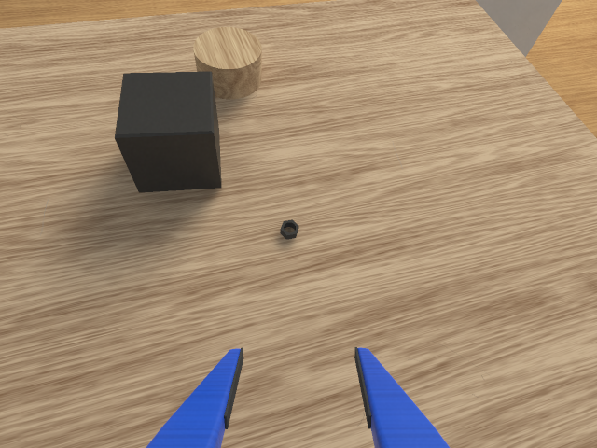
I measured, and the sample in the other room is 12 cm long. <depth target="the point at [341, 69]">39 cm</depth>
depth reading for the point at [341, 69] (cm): 39
